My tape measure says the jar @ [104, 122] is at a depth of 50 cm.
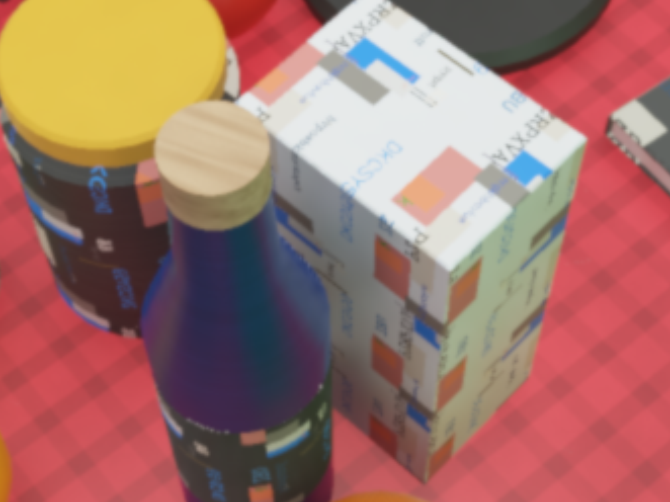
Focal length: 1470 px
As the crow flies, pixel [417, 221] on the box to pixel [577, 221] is 22 cm.
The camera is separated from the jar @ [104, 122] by 50 cm.
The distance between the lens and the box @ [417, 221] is 44 cm.
